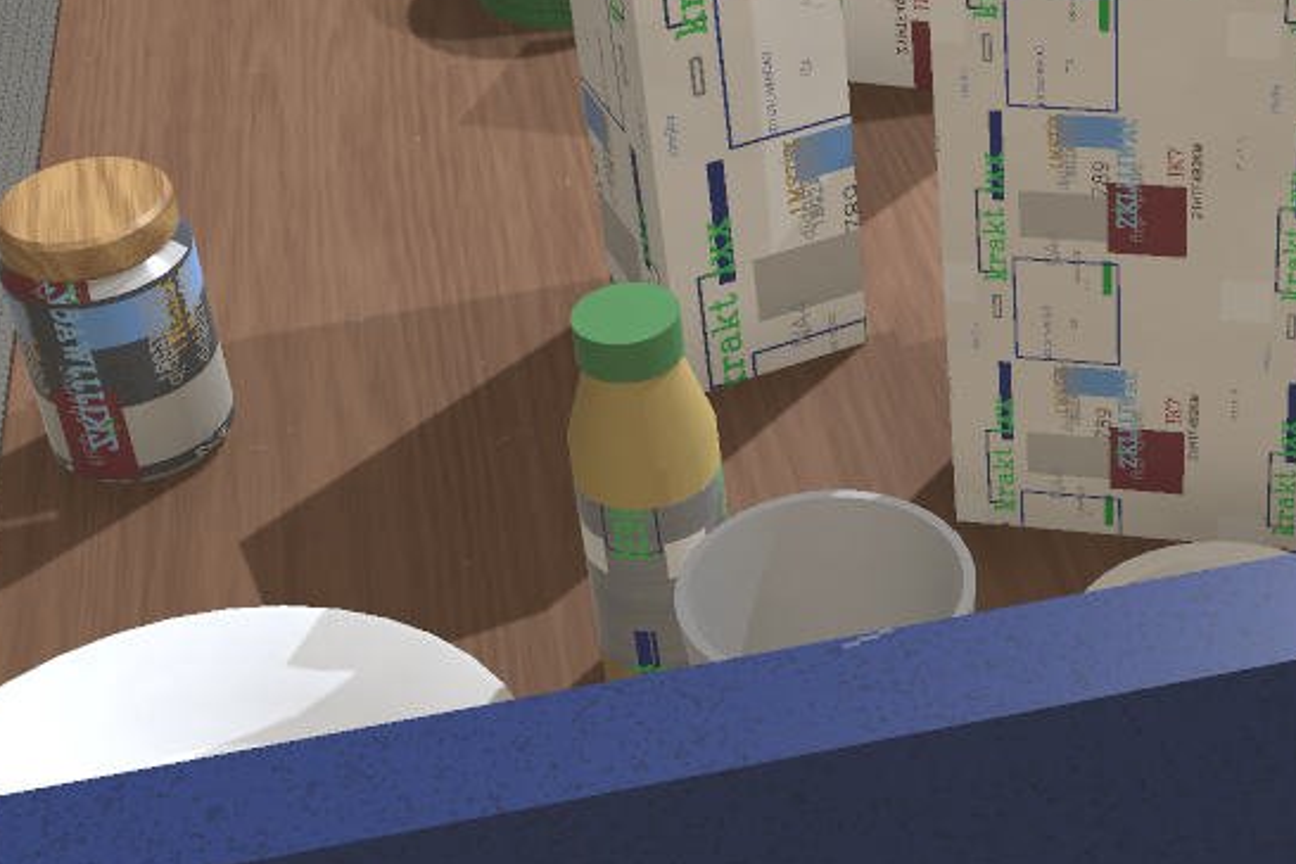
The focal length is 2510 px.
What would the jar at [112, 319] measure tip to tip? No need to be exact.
11 centimeters
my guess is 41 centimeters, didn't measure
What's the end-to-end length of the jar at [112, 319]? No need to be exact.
11 centimeters
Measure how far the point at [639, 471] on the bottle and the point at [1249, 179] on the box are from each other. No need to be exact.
19 centimeters
